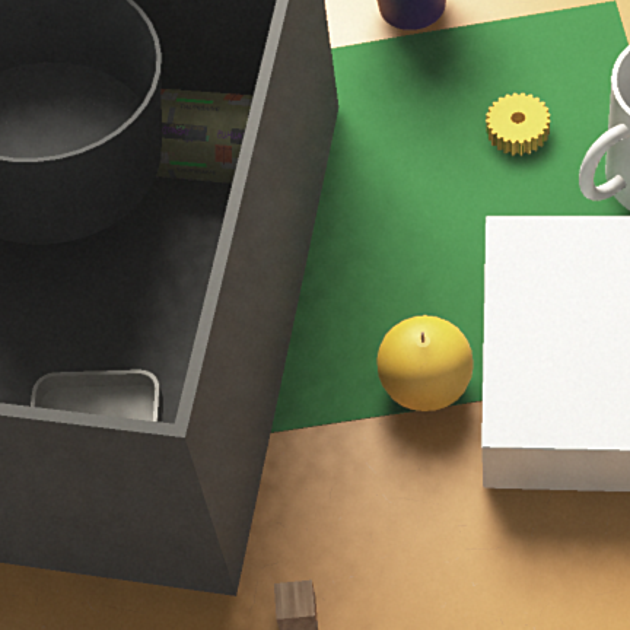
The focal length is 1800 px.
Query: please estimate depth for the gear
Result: That's 131.2 cm.
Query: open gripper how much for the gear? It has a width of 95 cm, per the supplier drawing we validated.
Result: I think there's been a mix-up: it looks like 4.4 cm, not 95 cm.
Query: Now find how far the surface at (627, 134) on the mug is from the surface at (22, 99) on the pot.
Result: My estimate is 42.7 cm.
